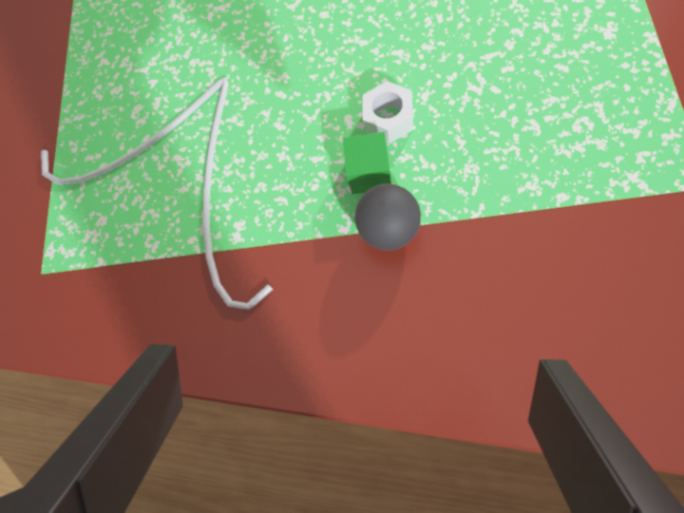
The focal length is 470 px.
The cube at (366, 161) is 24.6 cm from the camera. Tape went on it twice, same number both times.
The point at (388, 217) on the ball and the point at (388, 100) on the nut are 8.7 cm apart.
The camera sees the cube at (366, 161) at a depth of 24.6 cm.
